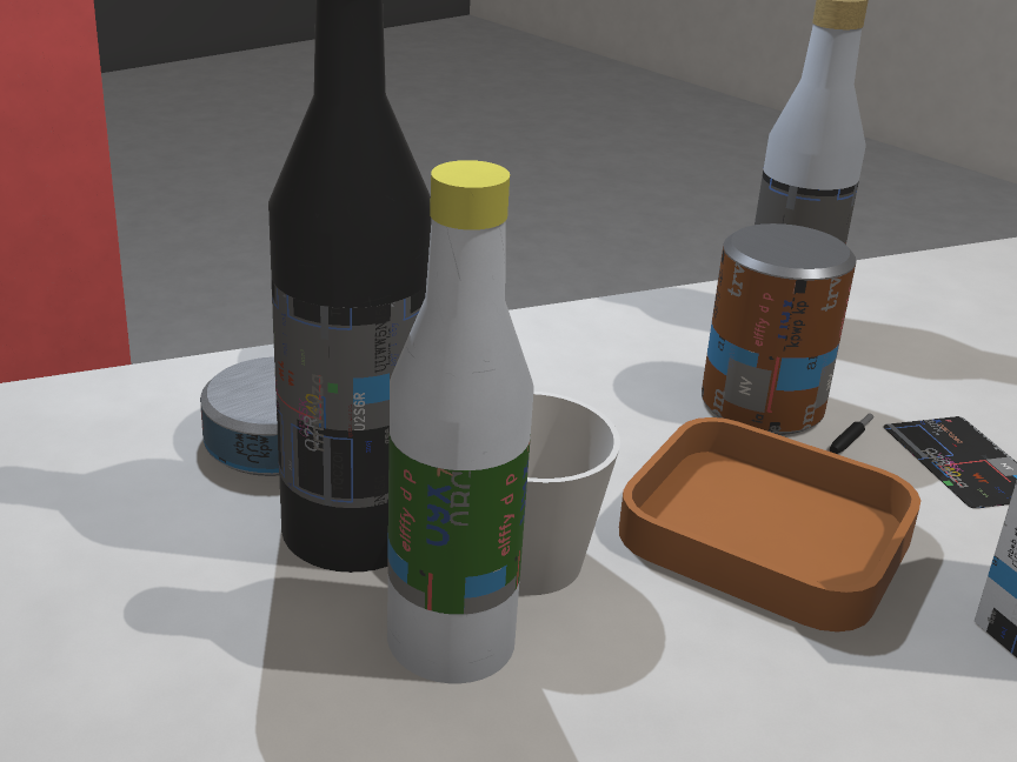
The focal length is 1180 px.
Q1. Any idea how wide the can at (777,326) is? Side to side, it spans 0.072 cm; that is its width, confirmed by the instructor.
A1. It looks closer to 0.072m, so I'd double-check that 0.072 cm.

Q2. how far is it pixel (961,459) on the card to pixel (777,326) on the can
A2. about 0.135m

